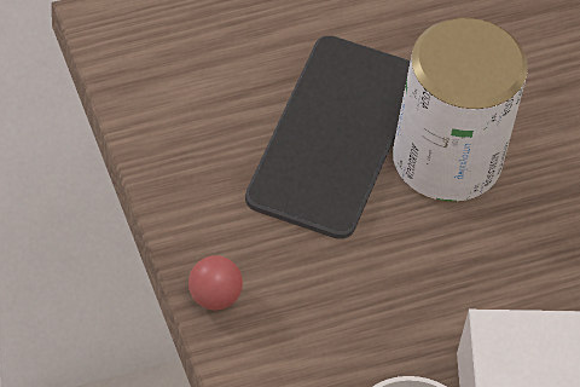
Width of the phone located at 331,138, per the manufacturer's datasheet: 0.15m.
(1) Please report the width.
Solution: 0.15m
